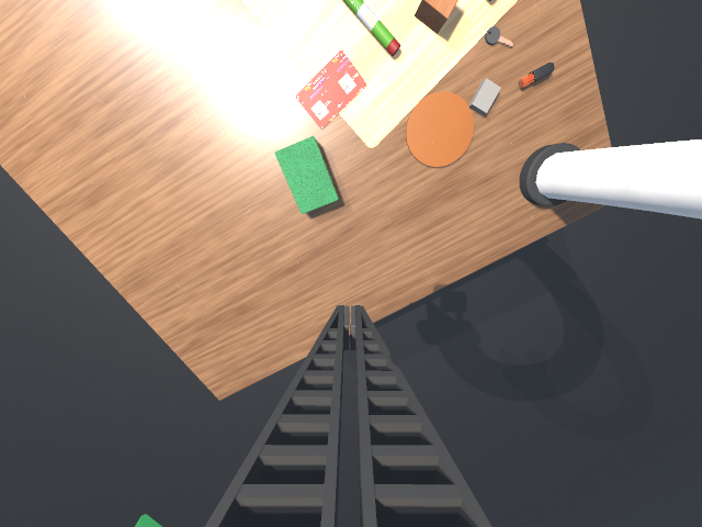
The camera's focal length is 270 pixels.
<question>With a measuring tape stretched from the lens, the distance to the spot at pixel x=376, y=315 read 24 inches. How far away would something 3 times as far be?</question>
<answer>72 inches</answer>
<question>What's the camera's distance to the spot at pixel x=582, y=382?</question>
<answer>around 67.7 inches</answer>
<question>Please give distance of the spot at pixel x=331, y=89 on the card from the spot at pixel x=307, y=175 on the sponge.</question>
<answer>around 6 inches</answer>
